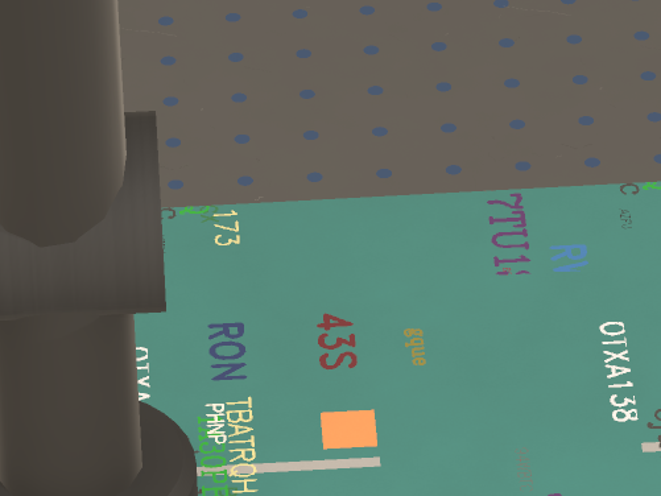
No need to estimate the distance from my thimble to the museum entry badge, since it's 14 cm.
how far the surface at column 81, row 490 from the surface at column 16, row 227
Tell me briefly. It's about 11 cm.
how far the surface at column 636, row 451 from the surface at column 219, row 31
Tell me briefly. My estimate is 154 cm.
